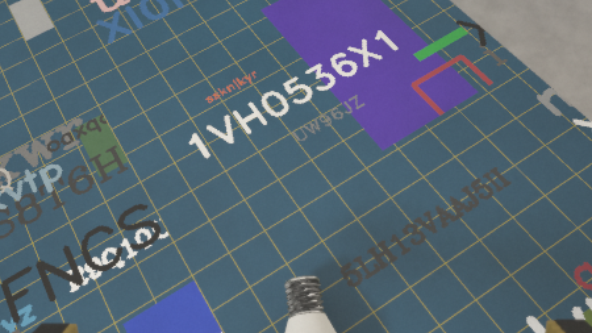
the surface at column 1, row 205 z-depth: 22.6 centimetres
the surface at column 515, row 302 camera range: 18.7 centimetres
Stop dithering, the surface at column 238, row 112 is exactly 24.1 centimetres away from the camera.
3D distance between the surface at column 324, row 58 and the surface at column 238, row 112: 5.3 centimetres
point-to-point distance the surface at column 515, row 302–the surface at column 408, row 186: 6.3 centimetres
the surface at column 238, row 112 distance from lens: 24.1 centimetres
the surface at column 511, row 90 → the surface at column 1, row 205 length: 24.6 centimetres
